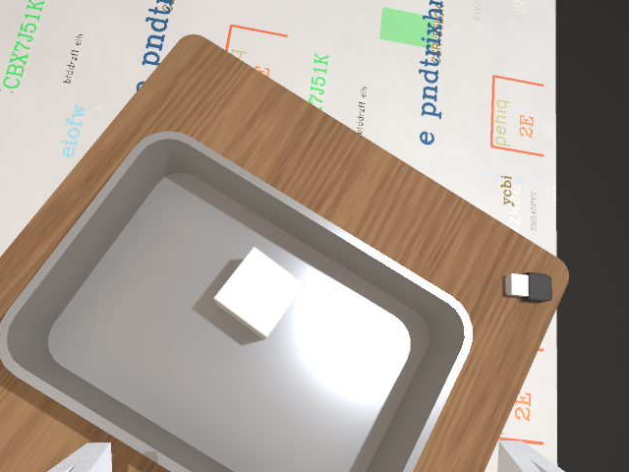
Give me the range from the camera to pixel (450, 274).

Approx. 46.1 cm

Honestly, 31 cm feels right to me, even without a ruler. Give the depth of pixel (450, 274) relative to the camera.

Approx. 46.1 cm

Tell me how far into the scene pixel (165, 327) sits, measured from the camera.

Approx. 41.1 cm

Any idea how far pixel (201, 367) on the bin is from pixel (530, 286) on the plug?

Approx. 30.1 cm

